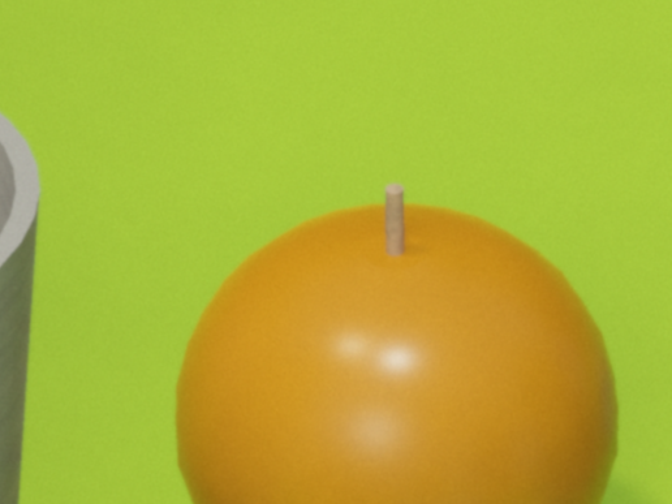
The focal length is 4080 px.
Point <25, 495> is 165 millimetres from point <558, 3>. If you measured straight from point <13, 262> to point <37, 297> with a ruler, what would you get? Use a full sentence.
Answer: Measured in 3D, the distance from point <13, 262> to point <37, 297> is 147 millimetres.
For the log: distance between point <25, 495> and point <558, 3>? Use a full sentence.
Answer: Going straight from point <25, 495> to point <558, 3> covers 165 millimetres.
